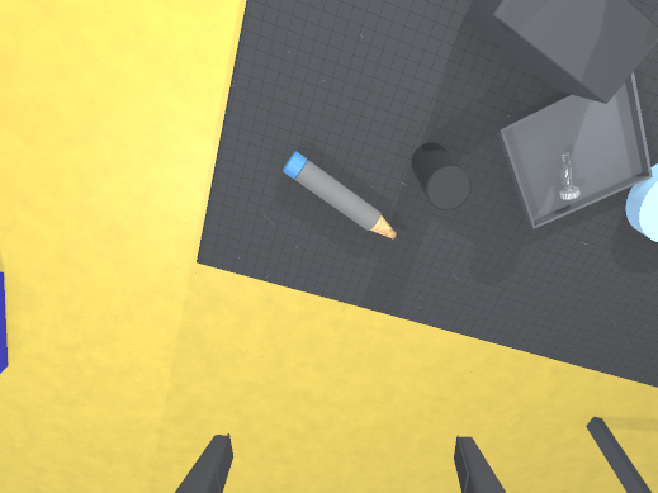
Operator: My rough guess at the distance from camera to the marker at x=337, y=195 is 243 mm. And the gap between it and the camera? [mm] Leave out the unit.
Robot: 337
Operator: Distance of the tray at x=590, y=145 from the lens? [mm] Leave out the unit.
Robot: 328
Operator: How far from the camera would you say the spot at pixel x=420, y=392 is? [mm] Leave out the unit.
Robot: 1515
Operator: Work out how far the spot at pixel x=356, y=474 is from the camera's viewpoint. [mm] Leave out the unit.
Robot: 1722
